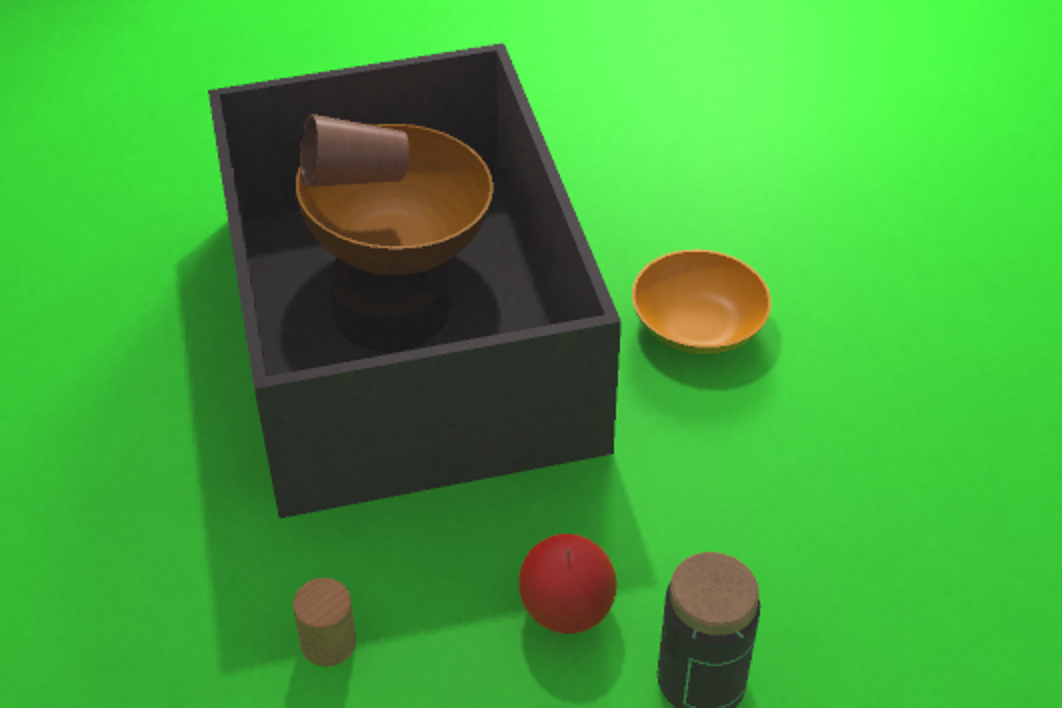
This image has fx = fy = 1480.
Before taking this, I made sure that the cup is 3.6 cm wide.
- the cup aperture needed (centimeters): 3.6
